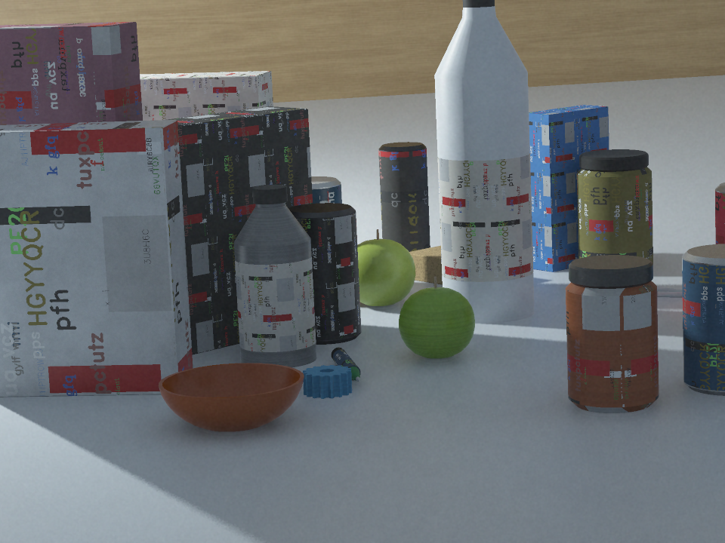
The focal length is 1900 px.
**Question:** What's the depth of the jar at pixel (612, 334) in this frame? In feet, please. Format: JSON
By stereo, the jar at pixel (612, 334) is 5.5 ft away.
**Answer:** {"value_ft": 5.5}

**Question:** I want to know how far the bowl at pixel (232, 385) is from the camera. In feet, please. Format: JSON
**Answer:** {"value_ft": 5.8}

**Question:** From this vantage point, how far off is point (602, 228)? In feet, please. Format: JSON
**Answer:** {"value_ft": 7.6}

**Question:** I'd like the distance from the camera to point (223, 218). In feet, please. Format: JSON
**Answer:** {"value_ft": 6.6}

